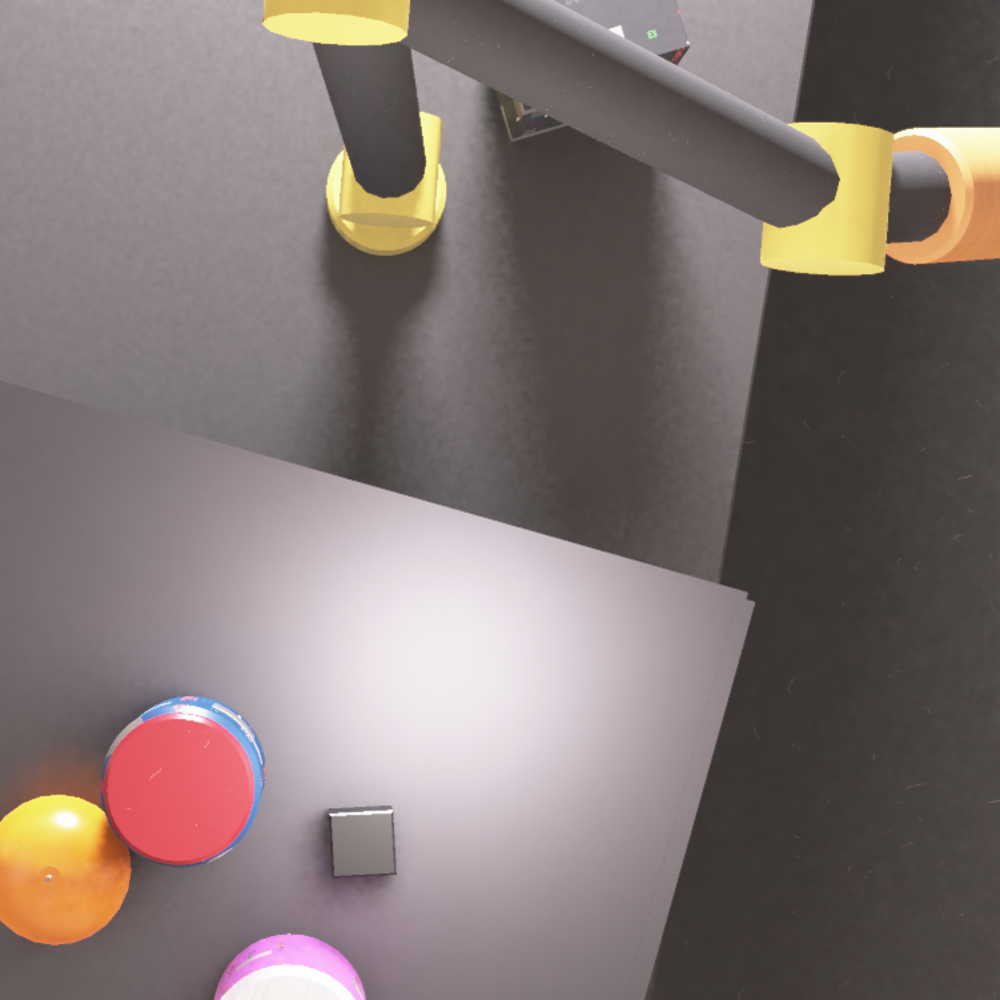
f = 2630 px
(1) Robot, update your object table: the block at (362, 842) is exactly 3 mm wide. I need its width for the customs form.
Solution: That 3 mm doesn't fit this picture. I'd estimate 3 cm.
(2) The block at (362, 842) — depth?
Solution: 125 cm.
